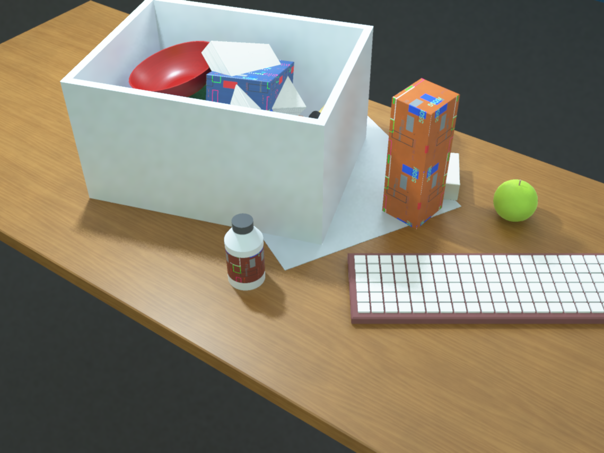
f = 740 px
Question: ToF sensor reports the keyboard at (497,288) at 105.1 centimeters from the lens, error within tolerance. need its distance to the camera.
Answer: 105.1 centimeters.

